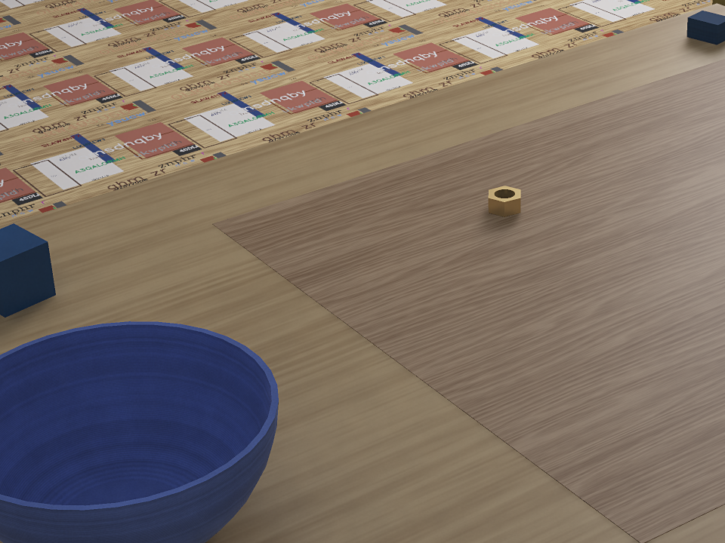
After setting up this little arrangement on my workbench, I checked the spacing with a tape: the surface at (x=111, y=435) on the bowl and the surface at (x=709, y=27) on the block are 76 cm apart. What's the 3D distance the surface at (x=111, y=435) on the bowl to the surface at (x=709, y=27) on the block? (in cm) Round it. 76 cm.
